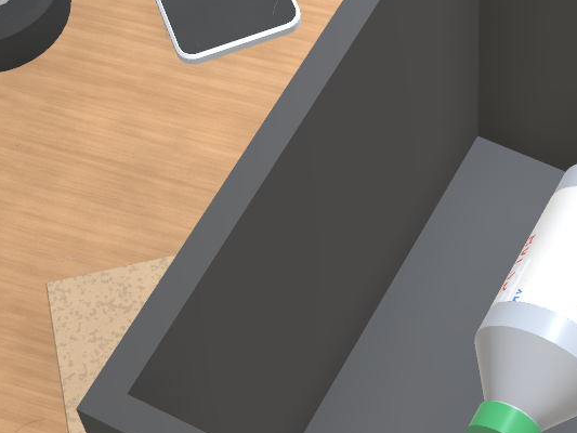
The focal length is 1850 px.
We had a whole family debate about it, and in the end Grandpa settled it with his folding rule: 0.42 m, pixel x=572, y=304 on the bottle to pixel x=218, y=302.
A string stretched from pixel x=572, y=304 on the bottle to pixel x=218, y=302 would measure 0.42 m.
